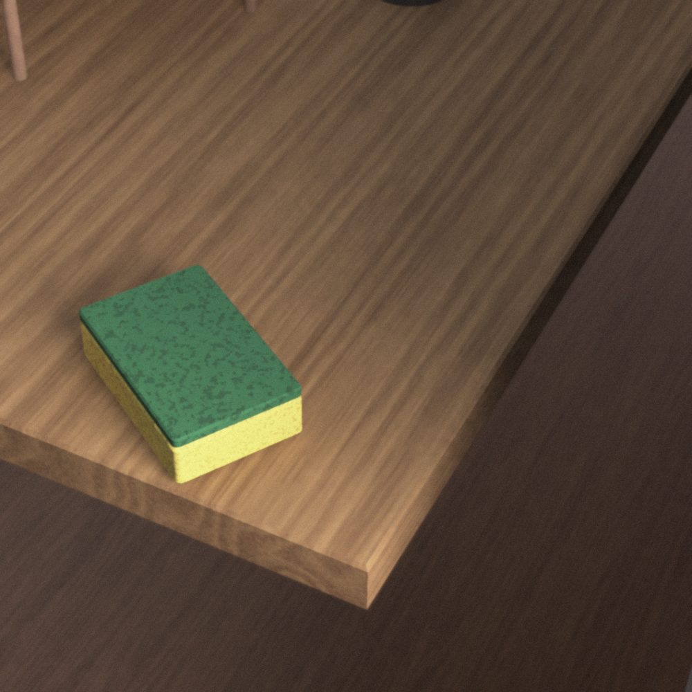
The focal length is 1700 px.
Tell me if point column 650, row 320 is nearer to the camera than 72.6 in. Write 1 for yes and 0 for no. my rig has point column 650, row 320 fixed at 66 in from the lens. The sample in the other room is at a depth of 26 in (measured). 1
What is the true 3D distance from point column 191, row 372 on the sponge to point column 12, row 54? ~9.7 in
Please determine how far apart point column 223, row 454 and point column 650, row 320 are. ~43.6 in
